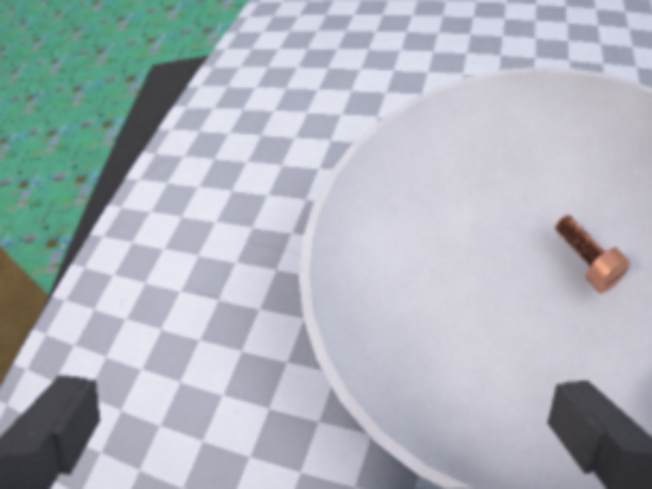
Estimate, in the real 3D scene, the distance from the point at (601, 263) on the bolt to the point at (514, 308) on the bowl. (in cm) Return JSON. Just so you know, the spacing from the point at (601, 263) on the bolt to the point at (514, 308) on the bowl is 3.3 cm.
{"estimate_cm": 3.3}
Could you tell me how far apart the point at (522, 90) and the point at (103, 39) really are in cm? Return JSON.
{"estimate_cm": 212.7}
